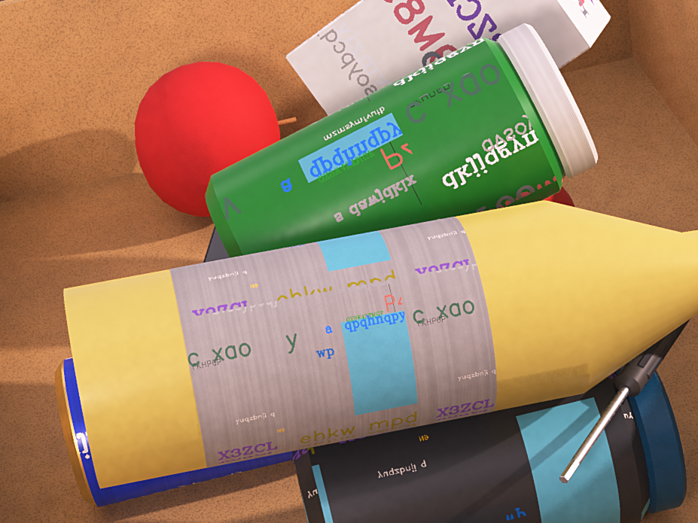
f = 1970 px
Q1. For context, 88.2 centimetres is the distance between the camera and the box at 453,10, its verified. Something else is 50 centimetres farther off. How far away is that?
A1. 138.2 centimetres.

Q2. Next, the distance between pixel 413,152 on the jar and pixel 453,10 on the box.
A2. 12.1 centimetres.

